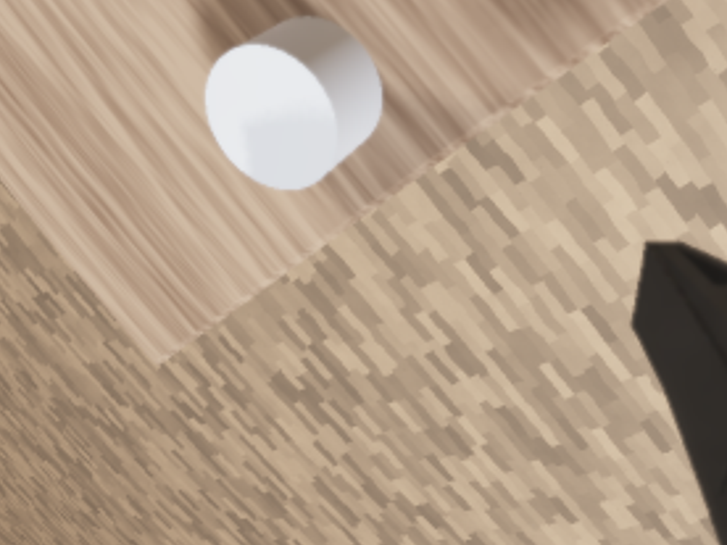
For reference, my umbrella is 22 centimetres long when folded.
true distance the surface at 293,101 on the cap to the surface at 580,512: 157.4 centimetres
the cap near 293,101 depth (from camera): 14.7 centimetres
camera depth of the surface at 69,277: 198.8 centimetres
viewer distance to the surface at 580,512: 156.8 centimetres
